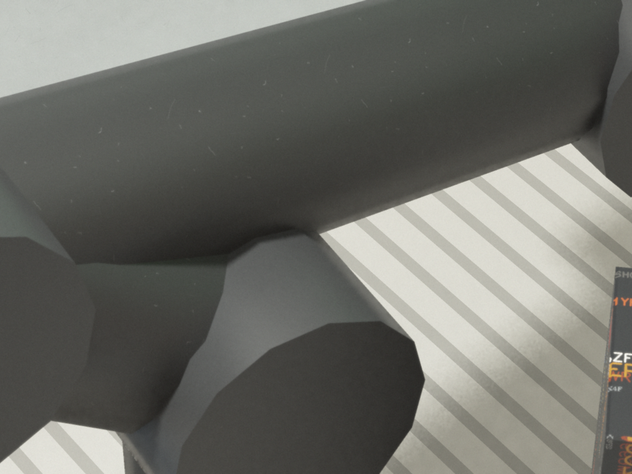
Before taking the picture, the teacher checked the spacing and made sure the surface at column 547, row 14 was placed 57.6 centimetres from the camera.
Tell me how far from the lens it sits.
57.6 centimetres
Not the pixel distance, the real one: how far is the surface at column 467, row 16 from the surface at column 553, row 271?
22.4 centimetres
